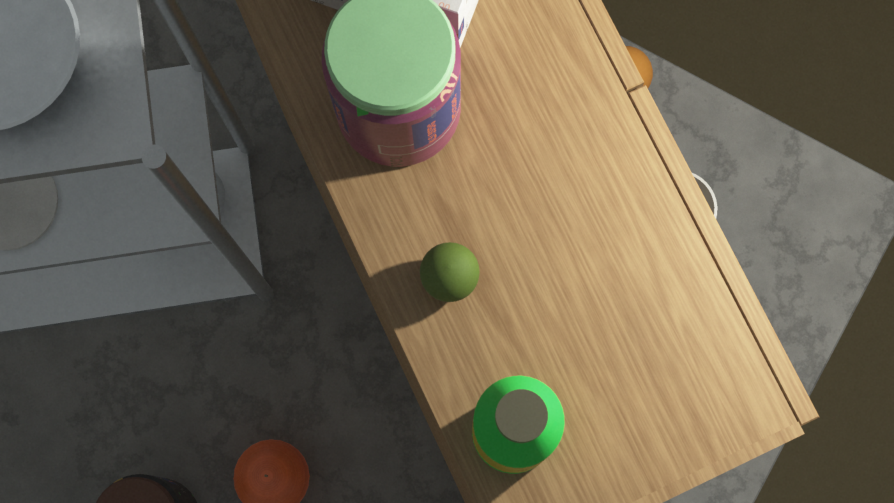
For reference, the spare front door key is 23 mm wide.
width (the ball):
39 mm
